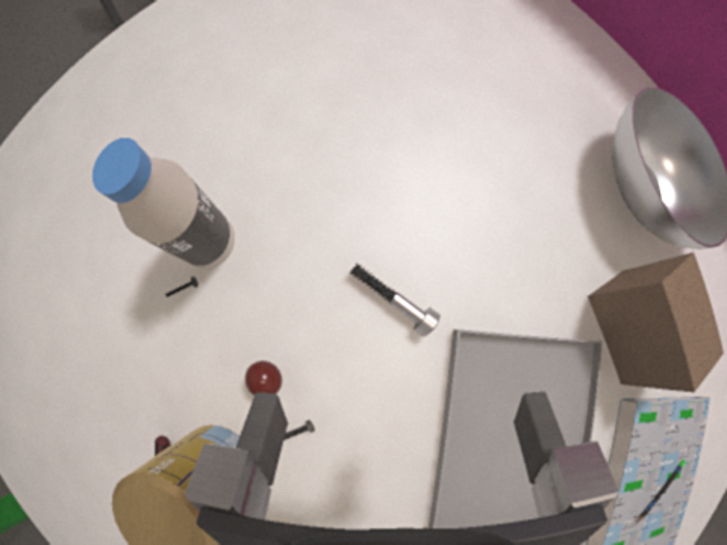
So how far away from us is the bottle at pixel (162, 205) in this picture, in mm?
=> 169 mm
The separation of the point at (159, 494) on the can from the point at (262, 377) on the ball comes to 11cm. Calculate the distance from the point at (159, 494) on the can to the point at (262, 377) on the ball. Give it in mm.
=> 110 mm
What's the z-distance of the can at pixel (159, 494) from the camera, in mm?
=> 133 mm
